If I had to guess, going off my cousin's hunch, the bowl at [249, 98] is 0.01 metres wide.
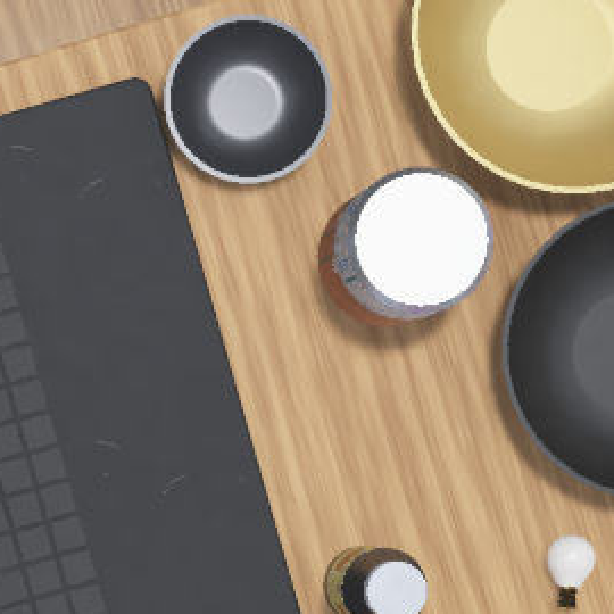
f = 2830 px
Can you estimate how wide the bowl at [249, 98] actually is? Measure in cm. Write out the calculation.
Distance from the camera ≈ 150.9 cm
Opposite edges: (164, 97), (330, 97)
Size in pixels = 330 - 164 = 166 px
Real size = distance from the camera * size in pixels / focal length = 150.9 * 166 / 2830 = 8.9 cm
